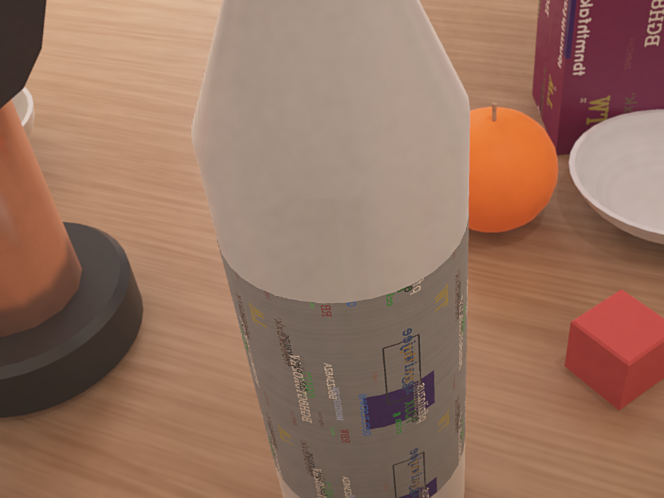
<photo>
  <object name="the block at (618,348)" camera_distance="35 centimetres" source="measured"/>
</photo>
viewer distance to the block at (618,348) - 35 centimetres
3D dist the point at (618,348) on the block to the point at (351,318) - 17 centimetres
